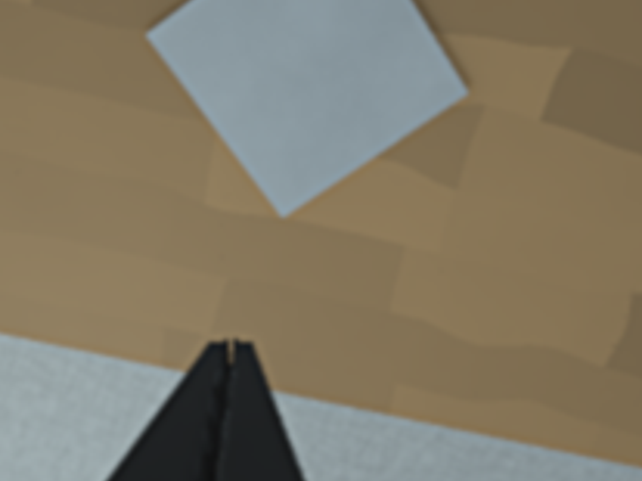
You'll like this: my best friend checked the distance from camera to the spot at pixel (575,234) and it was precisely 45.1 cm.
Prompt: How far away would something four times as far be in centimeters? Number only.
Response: 180.4

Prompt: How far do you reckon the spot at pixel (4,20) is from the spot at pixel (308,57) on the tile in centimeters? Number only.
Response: 14

